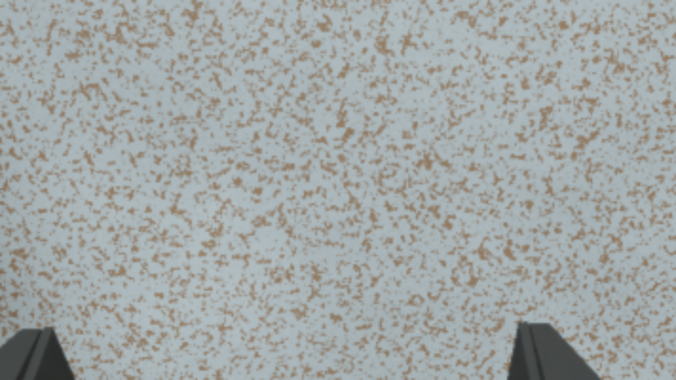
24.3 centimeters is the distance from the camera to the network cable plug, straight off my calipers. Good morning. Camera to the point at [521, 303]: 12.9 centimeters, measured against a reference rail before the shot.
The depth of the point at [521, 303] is 12.9 centimeters.
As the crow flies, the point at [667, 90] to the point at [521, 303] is 4.2 centimeters.
